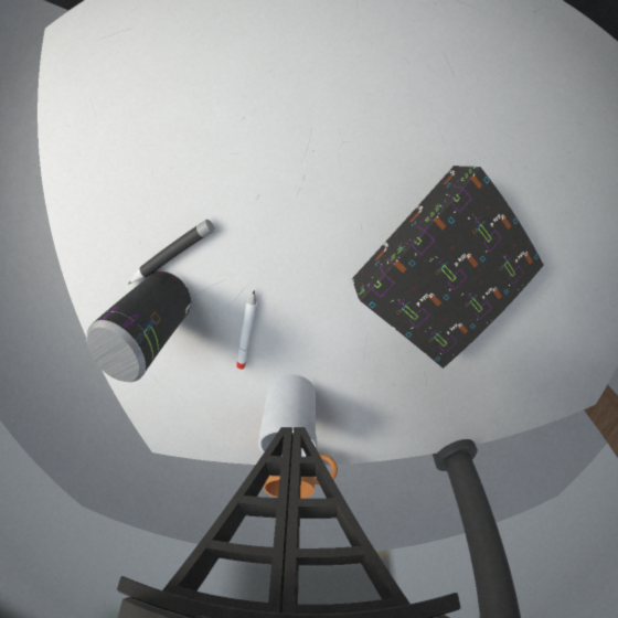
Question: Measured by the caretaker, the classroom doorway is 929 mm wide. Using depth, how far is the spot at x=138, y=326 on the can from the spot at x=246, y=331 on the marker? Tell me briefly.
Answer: Approximately 130 mm.

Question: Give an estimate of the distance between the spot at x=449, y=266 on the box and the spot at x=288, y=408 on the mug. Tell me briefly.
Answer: About 225 mm.

